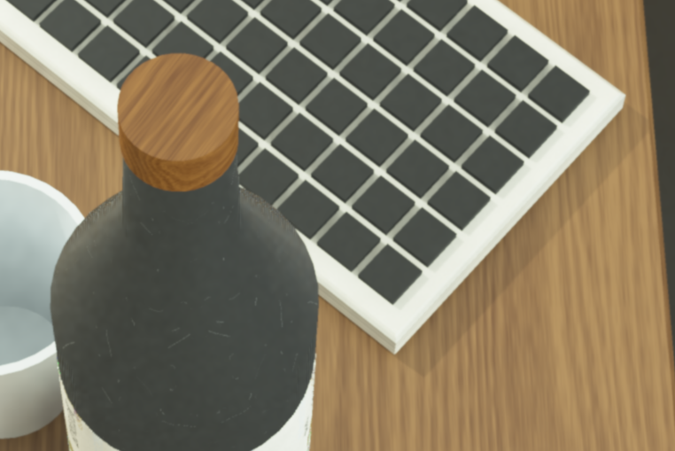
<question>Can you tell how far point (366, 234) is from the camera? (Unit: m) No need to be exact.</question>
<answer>Roughly 1 m.</answer>
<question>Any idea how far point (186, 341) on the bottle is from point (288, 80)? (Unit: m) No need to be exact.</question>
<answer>Roughly 0.27 m.</answer>
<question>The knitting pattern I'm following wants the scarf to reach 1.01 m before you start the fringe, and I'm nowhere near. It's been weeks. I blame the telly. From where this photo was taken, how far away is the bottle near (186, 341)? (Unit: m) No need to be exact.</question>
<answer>Roughly 0.77 m.</answer>
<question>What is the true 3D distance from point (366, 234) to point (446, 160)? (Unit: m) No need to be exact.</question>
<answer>Roughly 0.04 m.</answer>
